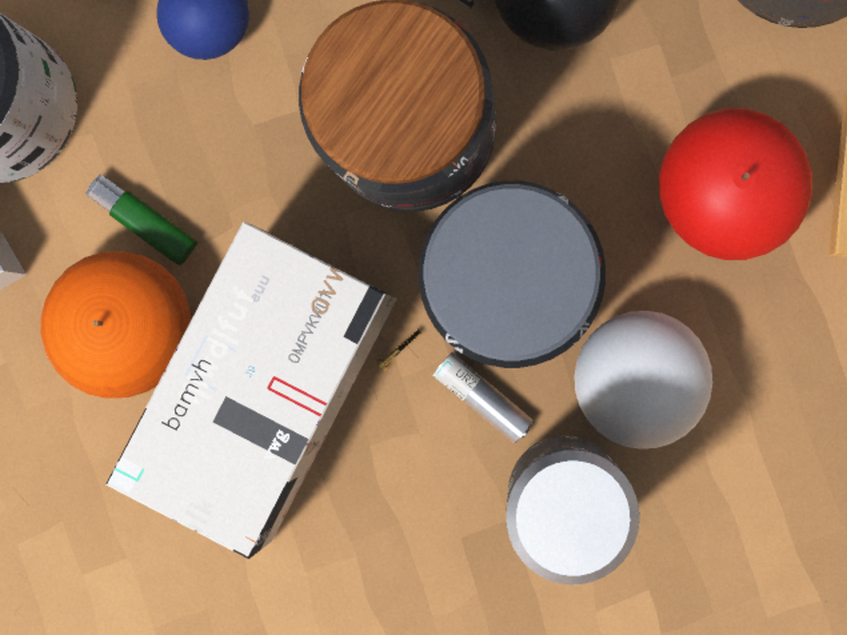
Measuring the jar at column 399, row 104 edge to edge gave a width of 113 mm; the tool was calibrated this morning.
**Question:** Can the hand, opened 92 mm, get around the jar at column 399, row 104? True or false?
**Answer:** false

